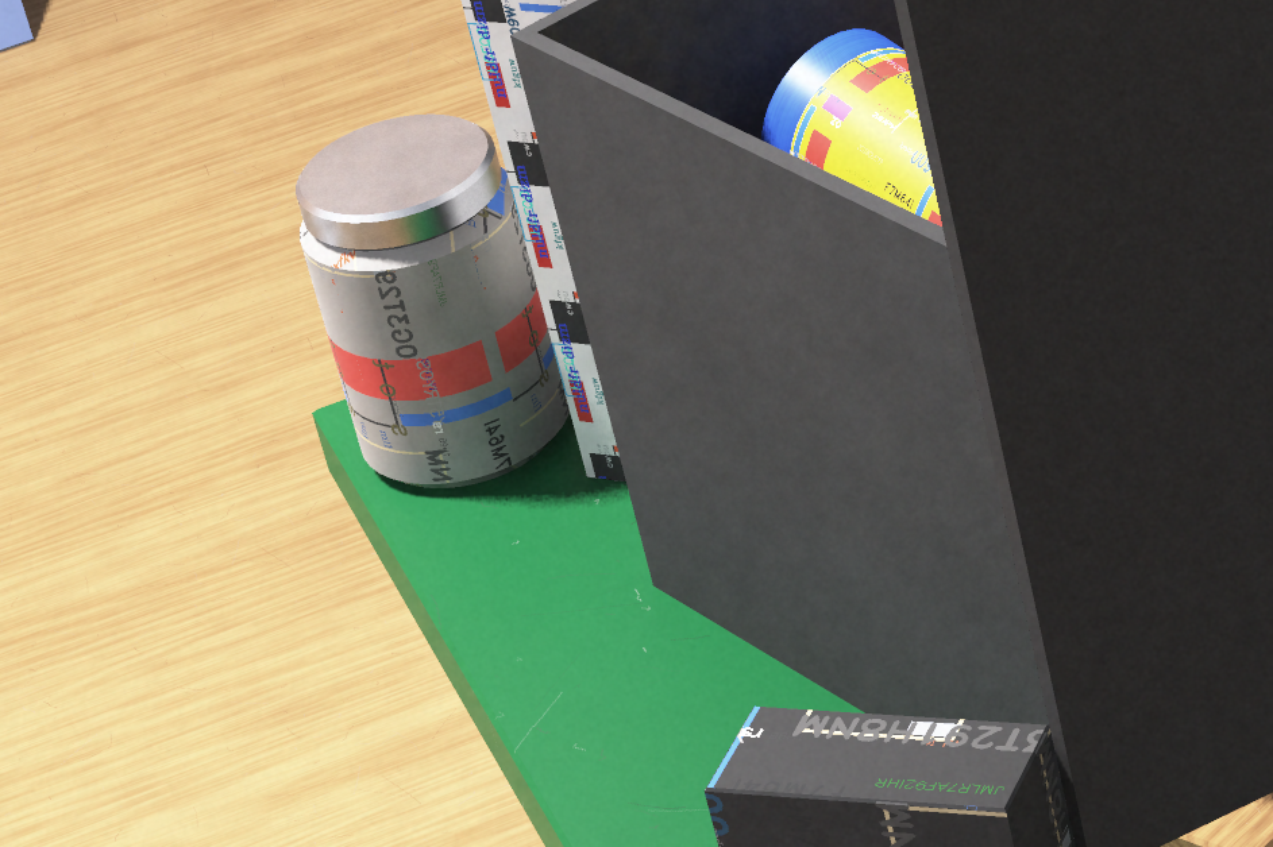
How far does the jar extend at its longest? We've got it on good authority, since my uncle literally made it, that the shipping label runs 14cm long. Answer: 13cm.
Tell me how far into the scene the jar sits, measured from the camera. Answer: 180cm.
